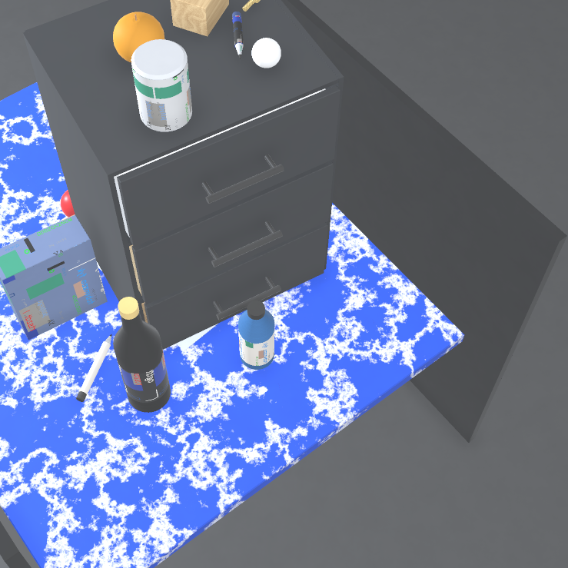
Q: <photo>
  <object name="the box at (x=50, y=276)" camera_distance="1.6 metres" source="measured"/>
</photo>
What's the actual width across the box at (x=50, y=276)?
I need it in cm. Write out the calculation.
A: Depth ≈ 160.0 cm (your figure)
Endpoints: (7, 297), (95, 257)
Span in the image = √((95 - 7)² + (297 - 257)²) = 97 px
Focal length ≈ 960 px
Real span = depth · span in the image / focal length = 160.0 · 97 / 960 = 16.2 cm
